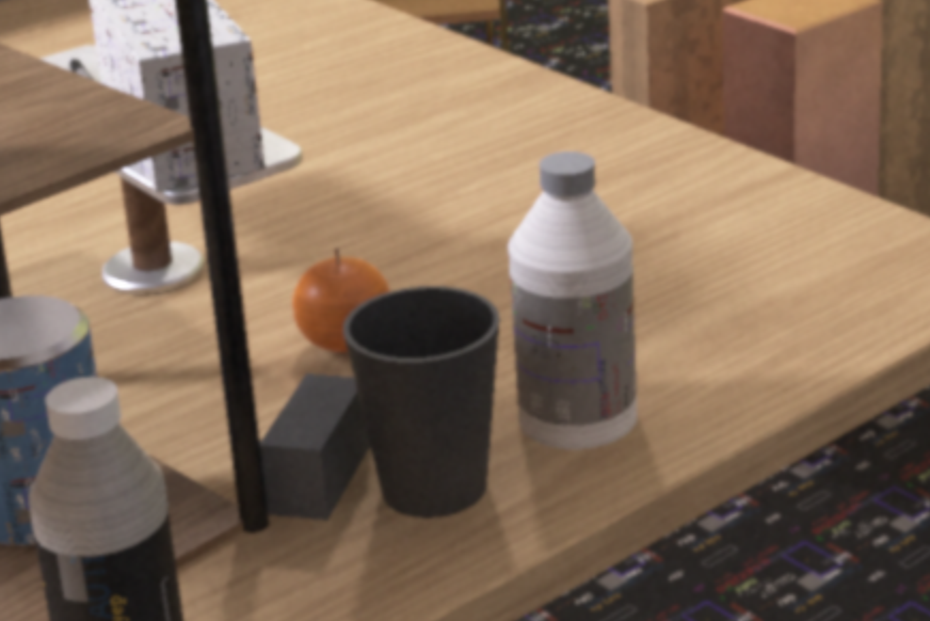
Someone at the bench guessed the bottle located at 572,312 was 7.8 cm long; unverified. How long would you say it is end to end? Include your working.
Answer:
Distance ≈ 105.8 cm
Edge pixels: (568, 152), (577, 446)
Size in pixels = √((577 − 568)² + (446 − 152)²) = 294 px
Focal length ≈ 1960 px
Physical size = distance × size in pixels ÷ focal length = 105.8 × 294 ÷ 1960 = 15.9 cm
